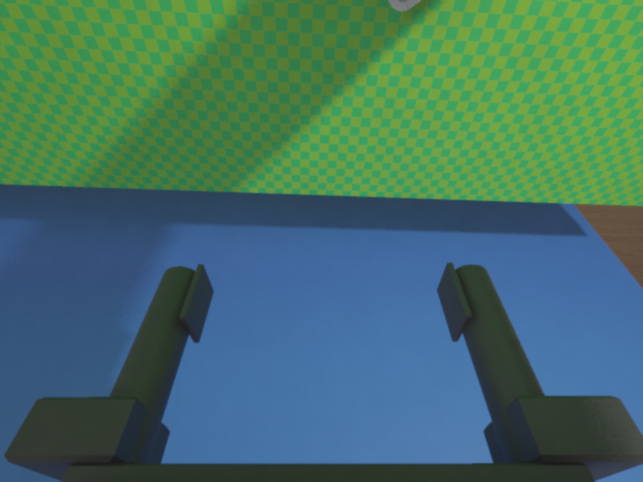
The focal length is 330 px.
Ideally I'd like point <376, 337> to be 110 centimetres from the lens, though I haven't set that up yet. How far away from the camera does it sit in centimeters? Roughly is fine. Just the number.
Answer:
45
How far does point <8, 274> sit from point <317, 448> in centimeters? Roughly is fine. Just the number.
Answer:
51
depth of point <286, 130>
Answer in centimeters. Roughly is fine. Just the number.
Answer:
34
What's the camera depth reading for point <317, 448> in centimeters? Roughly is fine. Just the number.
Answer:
36
